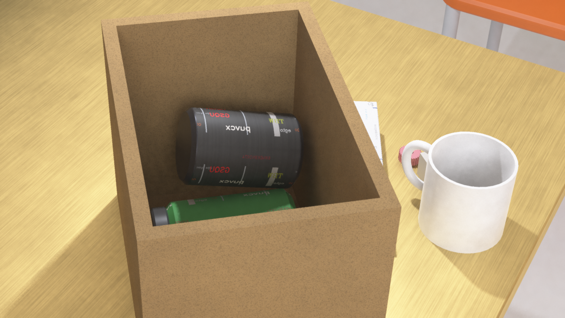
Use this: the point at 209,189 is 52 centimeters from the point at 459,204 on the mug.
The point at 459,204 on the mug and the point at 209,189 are 52 centimeters apart.
